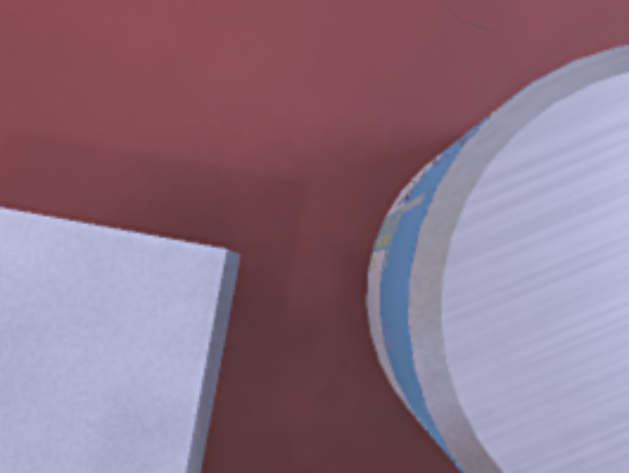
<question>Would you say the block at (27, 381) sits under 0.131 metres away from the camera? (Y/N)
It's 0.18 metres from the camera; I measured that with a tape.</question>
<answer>N</answer>
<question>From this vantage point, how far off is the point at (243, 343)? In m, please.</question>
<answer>0.229 metres</answer>
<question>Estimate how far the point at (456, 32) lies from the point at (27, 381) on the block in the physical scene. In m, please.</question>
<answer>0.099 metres</answer>
